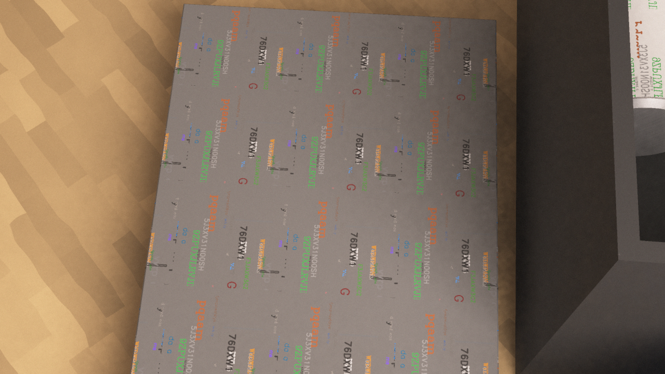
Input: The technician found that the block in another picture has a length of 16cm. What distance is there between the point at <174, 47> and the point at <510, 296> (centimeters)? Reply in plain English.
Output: Roughly 27.9 centimeters in a straight line.
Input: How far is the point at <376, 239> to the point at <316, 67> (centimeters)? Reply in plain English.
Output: Roughly 11.7 centimeters in a straight line.
